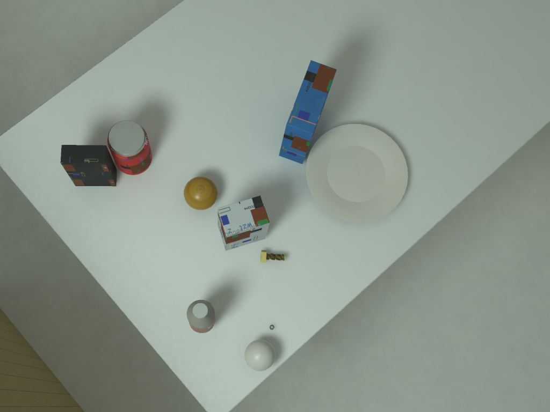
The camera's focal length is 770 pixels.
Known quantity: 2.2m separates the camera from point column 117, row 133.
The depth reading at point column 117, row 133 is 2.2m.
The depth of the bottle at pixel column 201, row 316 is 2.04m.
